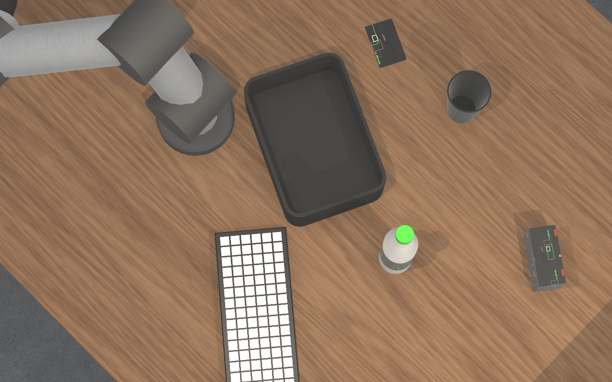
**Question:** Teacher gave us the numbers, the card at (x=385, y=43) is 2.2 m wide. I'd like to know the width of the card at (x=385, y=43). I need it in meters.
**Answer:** That 2.2 m doesn't fit this picture. I'd estimate 0.05 m.

